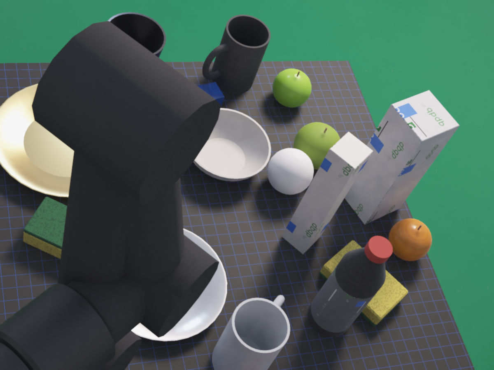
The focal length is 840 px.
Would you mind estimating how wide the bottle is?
58 mm
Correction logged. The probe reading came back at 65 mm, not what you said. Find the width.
65 mm
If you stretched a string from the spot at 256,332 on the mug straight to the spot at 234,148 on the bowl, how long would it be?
349 mm
